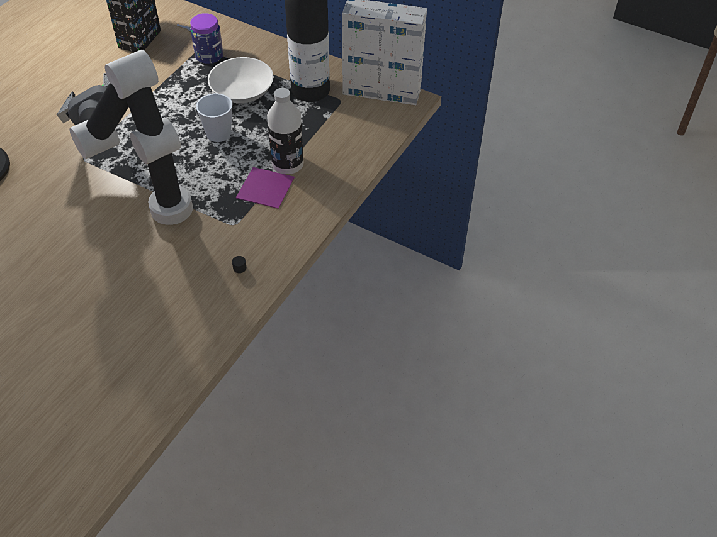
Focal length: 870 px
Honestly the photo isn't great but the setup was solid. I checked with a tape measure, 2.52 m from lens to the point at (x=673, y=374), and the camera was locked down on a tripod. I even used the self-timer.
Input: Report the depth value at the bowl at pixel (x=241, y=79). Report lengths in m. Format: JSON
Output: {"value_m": 1.94}
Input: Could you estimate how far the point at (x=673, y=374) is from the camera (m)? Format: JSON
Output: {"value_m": 2.52}
